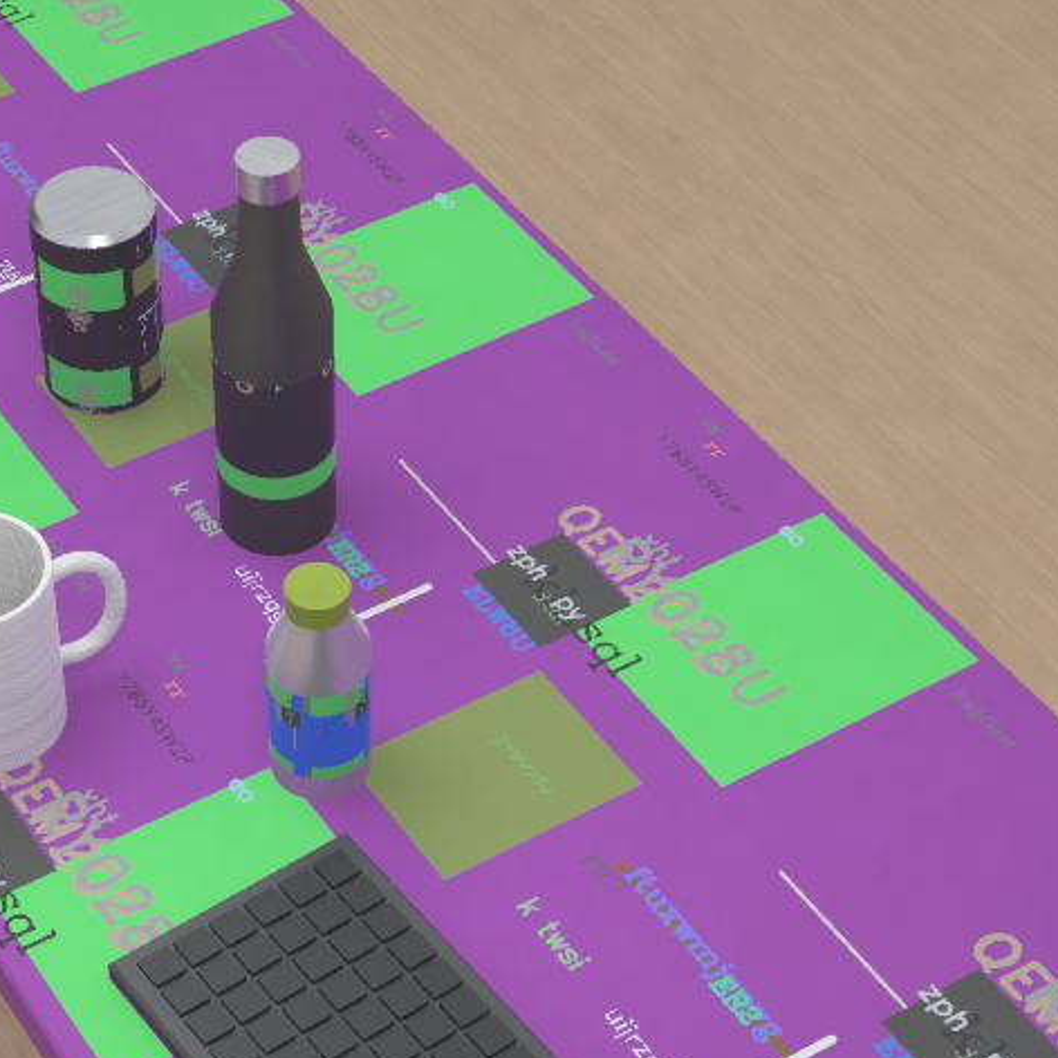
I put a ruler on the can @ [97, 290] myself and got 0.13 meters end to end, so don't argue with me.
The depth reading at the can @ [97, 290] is 1.5 meters.
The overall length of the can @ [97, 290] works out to 0.13 meters.
